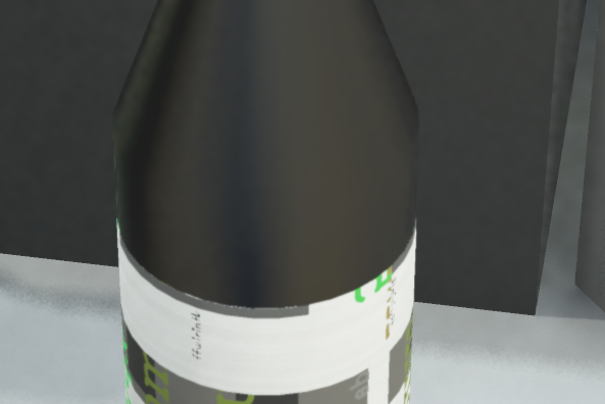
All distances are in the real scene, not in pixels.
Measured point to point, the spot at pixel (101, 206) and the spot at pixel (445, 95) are 9.9 cm apart.
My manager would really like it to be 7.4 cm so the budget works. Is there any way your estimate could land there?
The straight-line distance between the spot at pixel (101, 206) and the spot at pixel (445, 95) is 9.9 cm.
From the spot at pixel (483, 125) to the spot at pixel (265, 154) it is 16.4 cm.
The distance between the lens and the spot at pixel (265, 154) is 50.5 cm.
